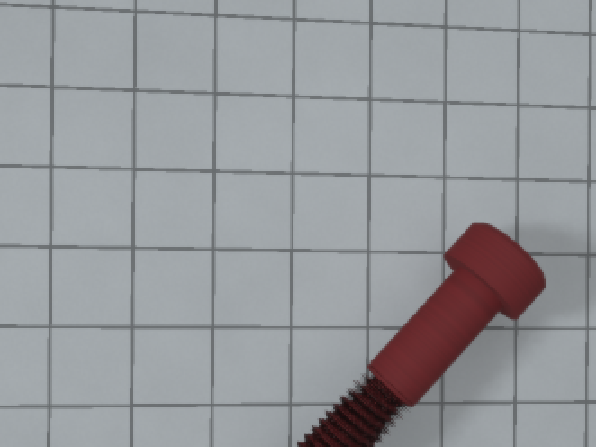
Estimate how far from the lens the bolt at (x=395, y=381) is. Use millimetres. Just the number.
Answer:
170
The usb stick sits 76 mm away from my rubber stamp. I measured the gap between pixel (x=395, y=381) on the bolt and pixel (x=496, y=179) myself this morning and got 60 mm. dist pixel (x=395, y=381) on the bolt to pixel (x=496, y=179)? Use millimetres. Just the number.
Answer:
60
